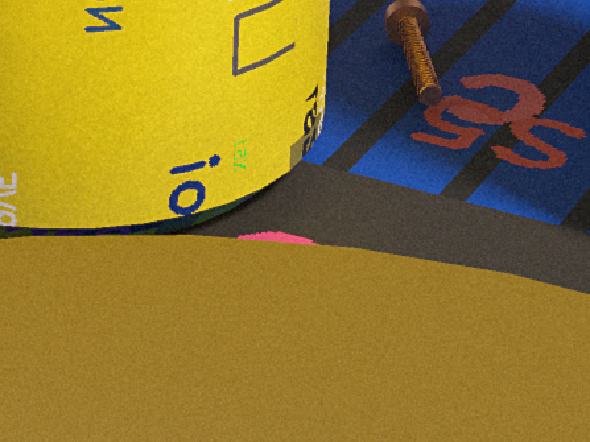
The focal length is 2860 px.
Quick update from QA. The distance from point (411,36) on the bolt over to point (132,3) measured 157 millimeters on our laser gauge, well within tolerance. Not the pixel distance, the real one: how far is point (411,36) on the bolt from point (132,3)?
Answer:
Straight-line distance, point (411,36) on the bolt to point (132,3): 157 millimeters.
